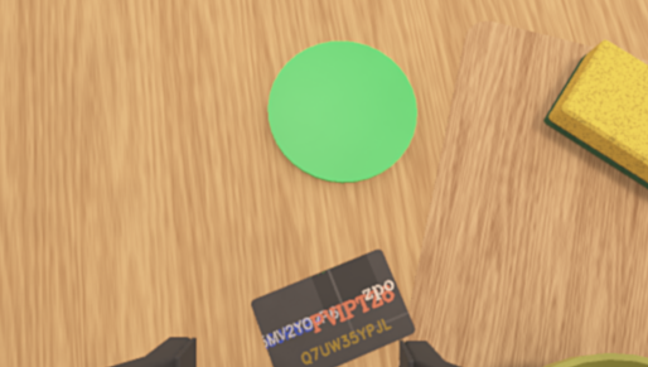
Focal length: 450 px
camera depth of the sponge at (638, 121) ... 0.278m.
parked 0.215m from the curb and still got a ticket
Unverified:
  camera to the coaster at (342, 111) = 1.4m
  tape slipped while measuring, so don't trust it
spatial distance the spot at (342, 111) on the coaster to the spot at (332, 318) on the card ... 0.13m.
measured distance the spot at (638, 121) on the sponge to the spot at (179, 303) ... 0.299m.
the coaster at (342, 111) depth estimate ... 0.293m.
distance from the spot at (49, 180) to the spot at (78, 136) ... 0.032m.
